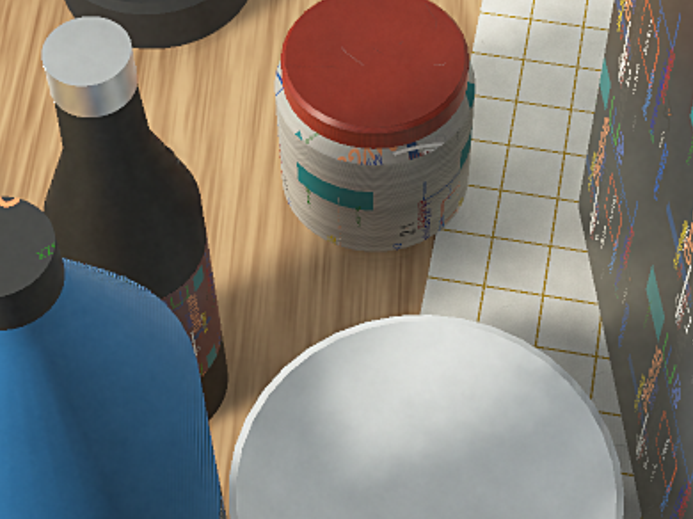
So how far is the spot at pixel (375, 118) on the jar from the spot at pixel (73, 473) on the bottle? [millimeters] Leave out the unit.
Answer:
292
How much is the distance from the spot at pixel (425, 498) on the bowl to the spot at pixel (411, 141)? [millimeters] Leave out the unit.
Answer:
152
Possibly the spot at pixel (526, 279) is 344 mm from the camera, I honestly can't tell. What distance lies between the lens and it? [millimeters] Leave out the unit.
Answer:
766
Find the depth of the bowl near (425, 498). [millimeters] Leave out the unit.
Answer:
704
